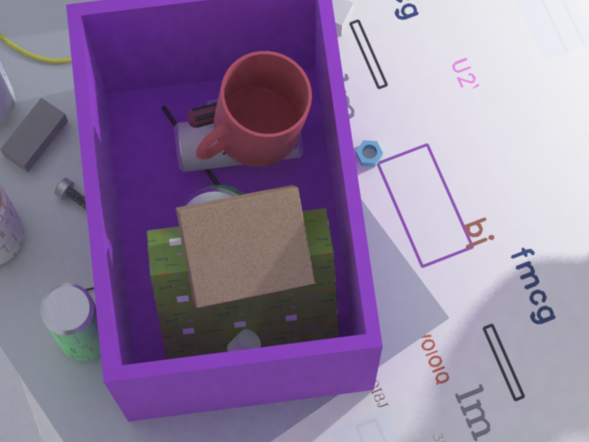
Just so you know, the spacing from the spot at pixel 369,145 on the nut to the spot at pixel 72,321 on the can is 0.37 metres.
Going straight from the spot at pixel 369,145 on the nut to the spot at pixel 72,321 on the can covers 0.37 metres.
